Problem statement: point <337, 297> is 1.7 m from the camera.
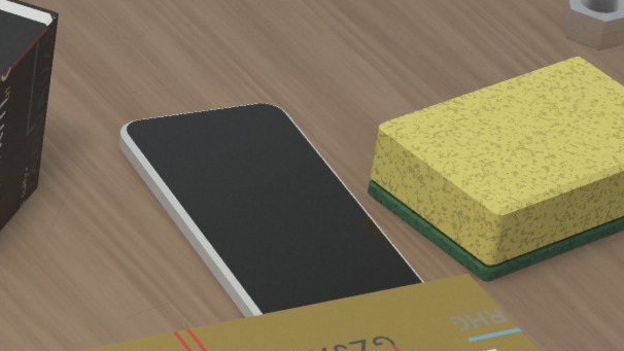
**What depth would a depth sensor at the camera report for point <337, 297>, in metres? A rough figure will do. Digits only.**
1.7

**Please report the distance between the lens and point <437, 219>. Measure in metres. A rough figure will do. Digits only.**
1.8

